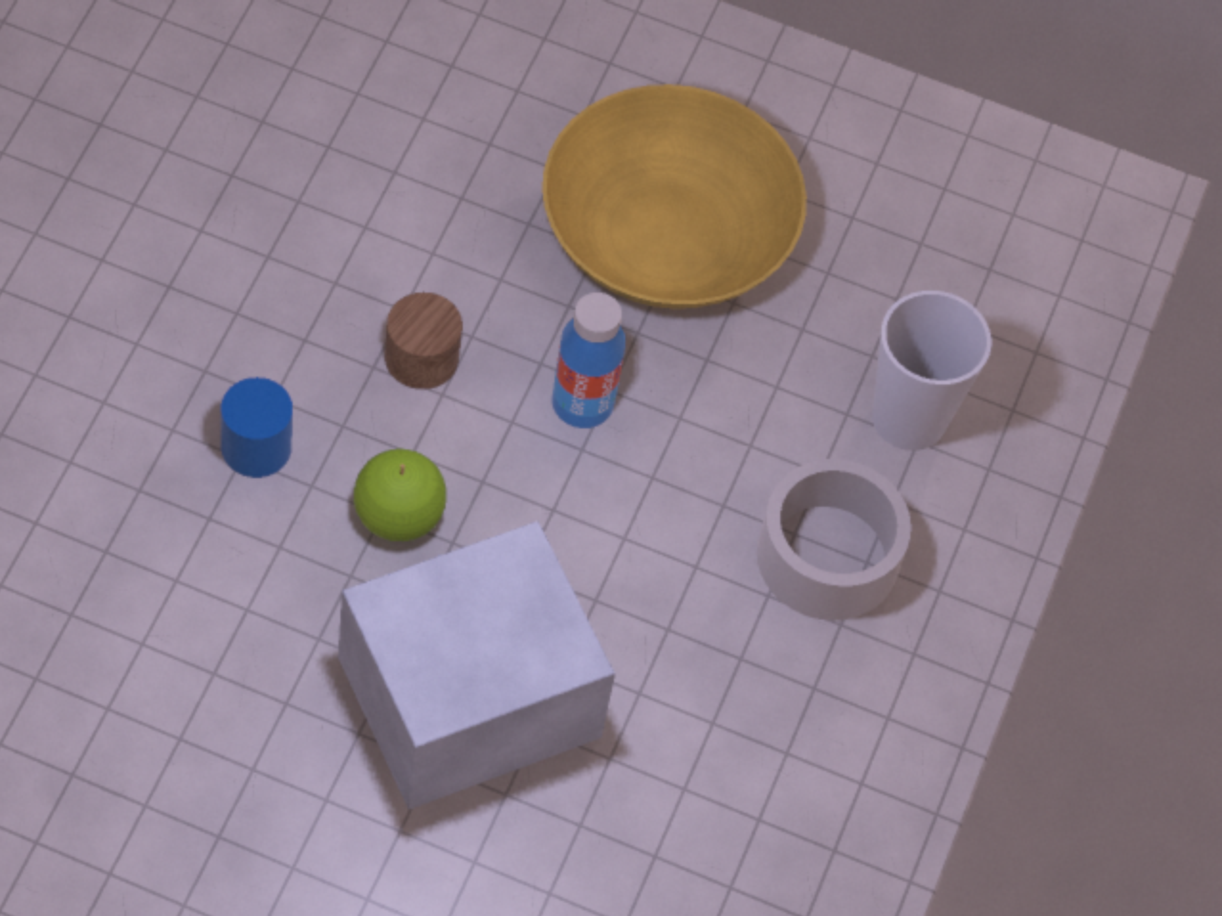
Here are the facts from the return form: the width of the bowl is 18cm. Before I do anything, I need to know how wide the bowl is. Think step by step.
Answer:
Real size = 18.0 cm (from the question)
There's nothing to calculate: the width is 18.0 cm.
